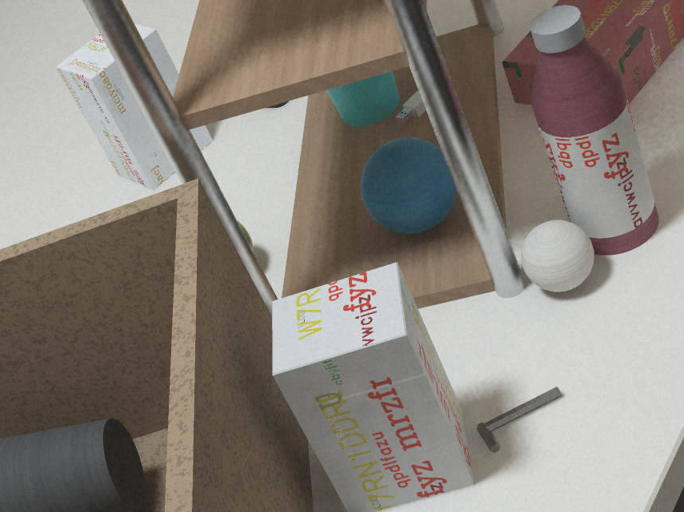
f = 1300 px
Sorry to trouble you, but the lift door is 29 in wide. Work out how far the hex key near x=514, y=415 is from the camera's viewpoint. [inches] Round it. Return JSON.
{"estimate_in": 30}
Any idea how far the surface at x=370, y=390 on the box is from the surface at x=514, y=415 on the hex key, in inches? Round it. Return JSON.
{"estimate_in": 4}
